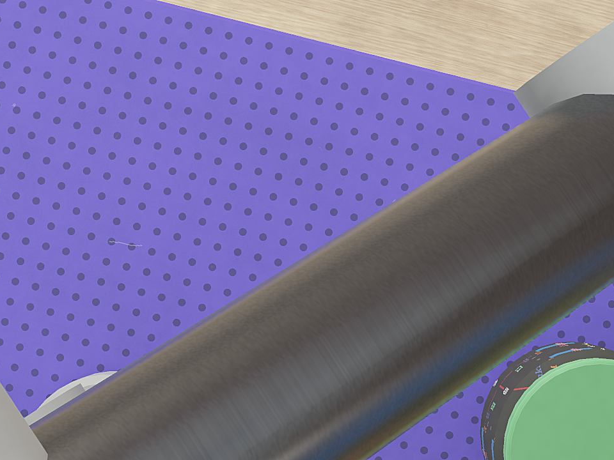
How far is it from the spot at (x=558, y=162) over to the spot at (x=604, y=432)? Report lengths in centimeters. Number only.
32.5
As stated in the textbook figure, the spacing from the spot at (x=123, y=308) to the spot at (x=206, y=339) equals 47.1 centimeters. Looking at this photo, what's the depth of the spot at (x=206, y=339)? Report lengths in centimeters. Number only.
40.5
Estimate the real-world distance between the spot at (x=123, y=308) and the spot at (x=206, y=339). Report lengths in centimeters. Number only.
47.1
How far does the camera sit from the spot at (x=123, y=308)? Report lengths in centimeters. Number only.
87.1
